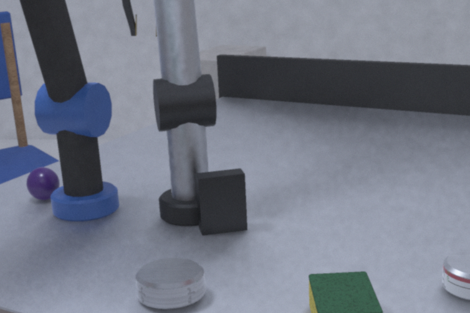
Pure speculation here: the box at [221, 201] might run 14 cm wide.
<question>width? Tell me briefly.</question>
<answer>roughly 7.1 cm</answer>
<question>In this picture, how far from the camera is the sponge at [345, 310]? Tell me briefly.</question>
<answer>83.2 cm or so.</answer>
